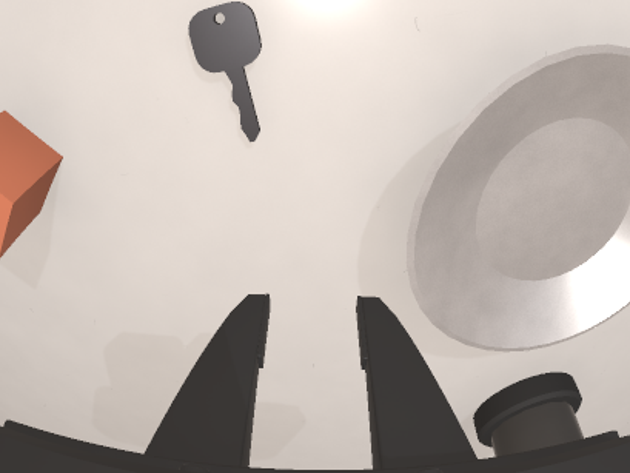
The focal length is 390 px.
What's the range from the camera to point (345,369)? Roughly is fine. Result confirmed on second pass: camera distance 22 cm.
No need to estimate: it's 22 cm.
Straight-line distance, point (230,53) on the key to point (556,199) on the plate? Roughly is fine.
I get 14 cm.
